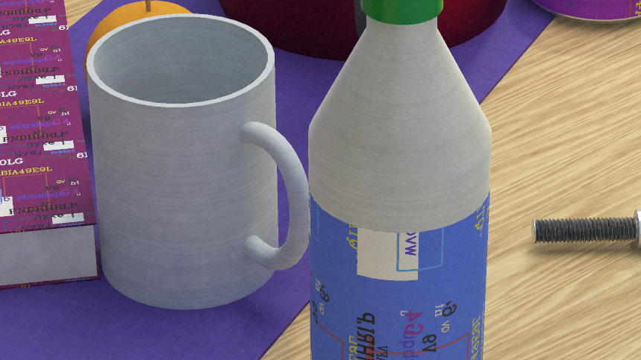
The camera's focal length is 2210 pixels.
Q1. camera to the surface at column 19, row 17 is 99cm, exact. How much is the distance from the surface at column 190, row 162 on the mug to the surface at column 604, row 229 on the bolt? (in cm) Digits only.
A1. 17.5

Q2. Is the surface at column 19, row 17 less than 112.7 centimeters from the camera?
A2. Yes

